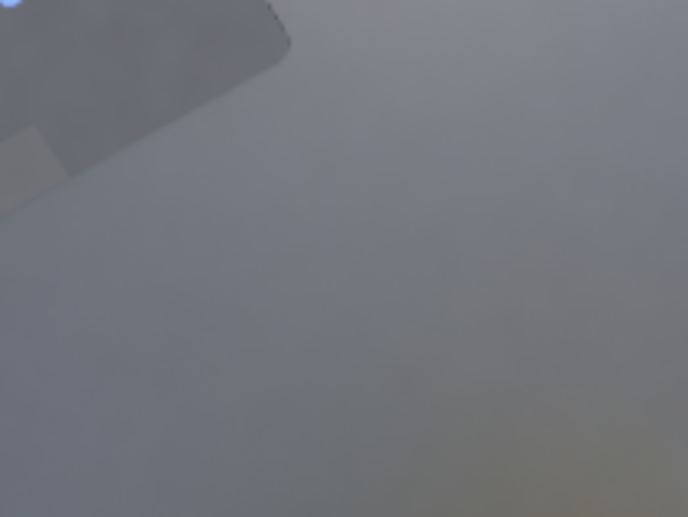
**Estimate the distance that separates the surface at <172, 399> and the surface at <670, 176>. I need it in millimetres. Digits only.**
82

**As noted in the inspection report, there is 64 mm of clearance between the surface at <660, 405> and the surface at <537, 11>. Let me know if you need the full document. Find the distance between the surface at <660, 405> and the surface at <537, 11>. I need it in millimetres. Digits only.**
64

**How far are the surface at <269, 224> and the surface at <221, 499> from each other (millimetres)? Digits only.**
47

